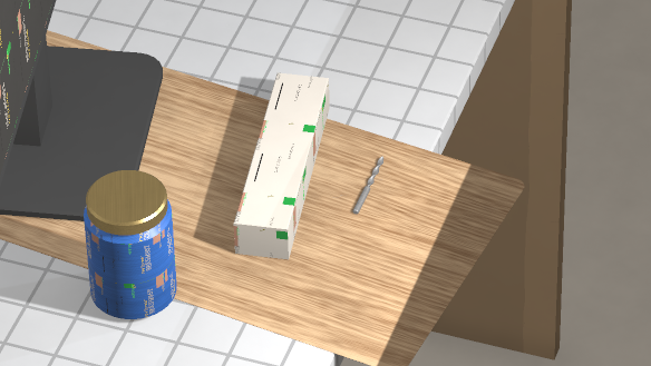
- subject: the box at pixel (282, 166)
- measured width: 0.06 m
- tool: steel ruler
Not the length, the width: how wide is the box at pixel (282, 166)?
0.06 m
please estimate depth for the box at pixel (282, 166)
Approx. 3.48 m
